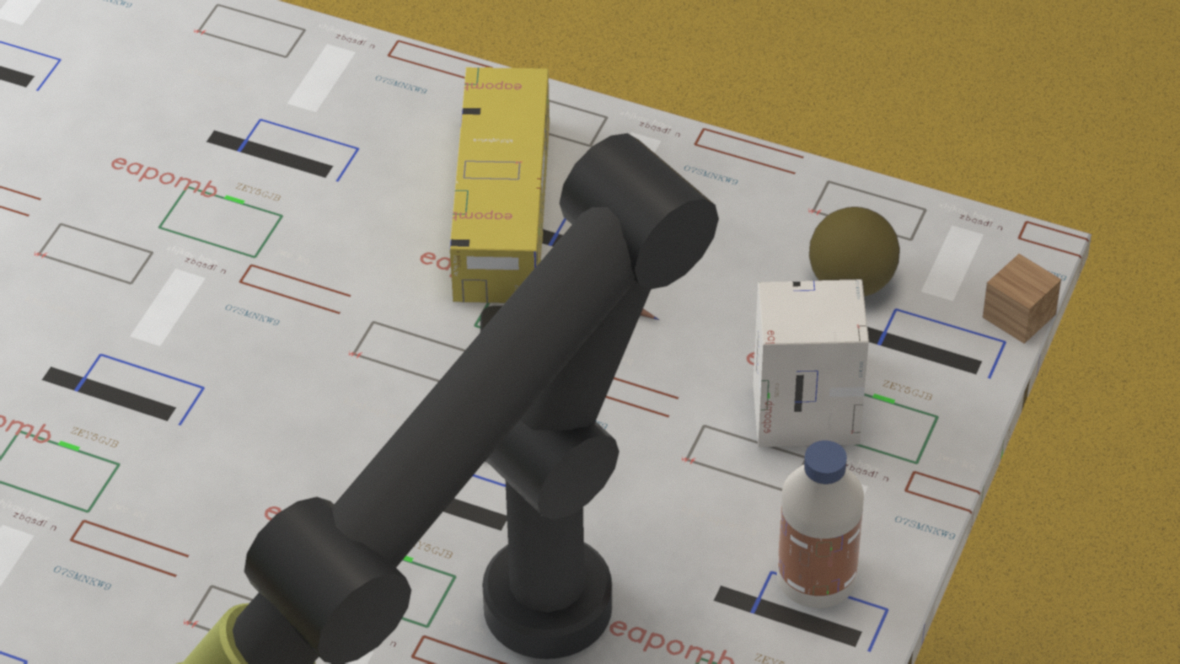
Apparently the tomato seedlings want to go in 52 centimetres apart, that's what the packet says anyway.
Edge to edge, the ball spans 7 centimetres.
